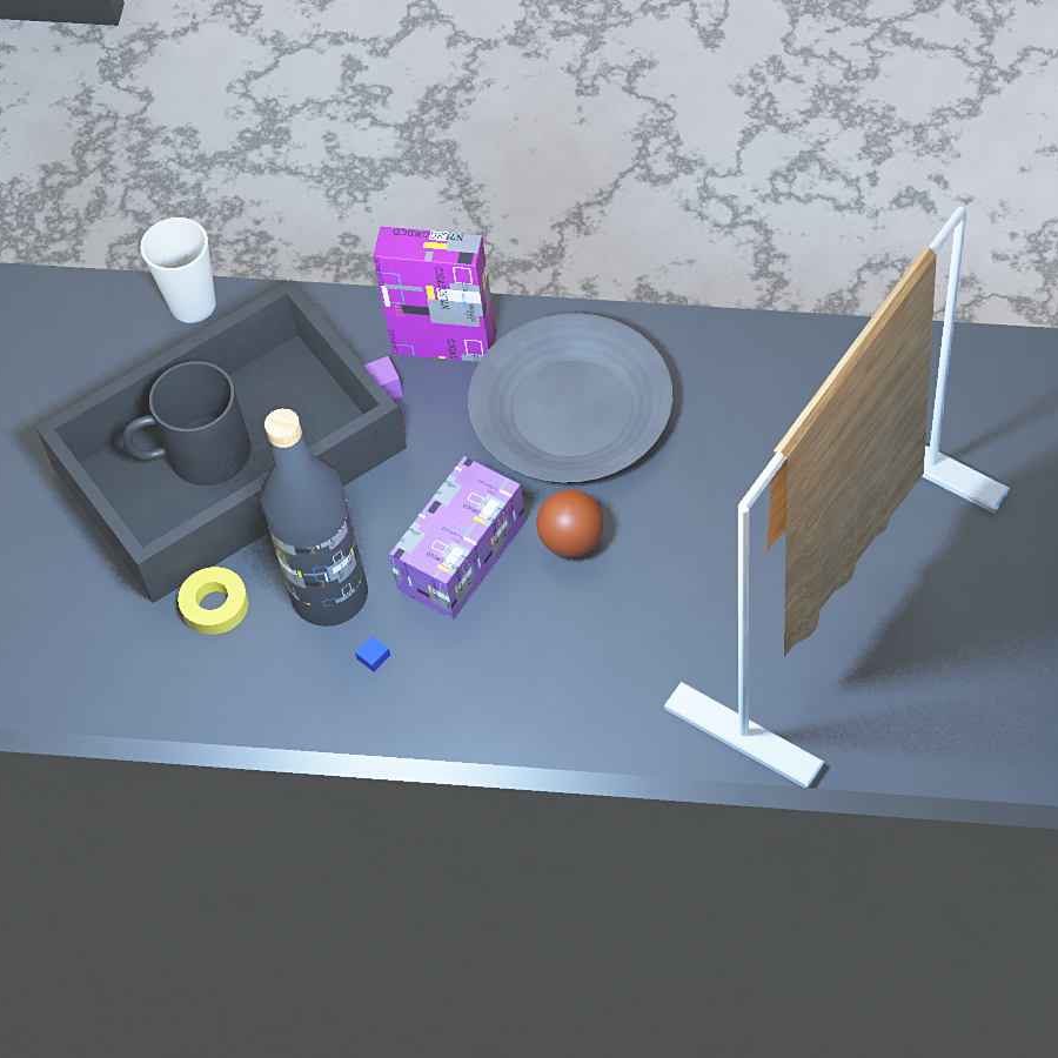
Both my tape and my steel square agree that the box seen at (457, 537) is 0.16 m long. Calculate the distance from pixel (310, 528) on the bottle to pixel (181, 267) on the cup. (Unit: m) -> 0.44 m.
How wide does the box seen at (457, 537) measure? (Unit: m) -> 0.1 m.
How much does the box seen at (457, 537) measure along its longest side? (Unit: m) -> 0.16 m.
